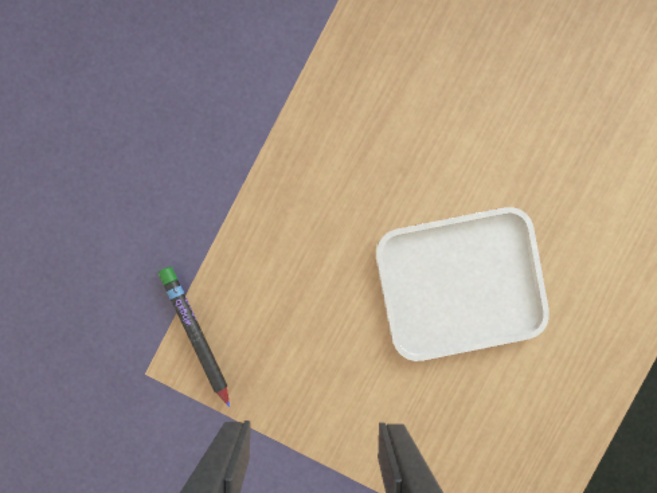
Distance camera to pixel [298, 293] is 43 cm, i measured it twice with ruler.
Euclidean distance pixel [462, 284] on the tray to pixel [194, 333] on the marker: 24.4 cm
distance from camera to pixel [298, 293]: 43 cm
